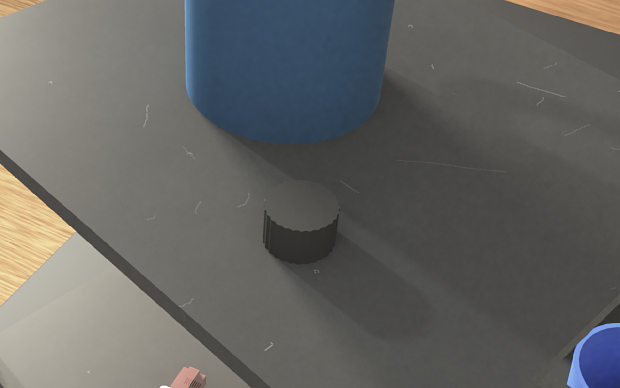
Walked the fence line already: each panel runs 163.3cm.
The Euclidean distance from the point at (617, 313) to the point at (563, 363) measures 7.4cm.
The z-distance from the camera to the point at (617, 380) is 60.6cm.
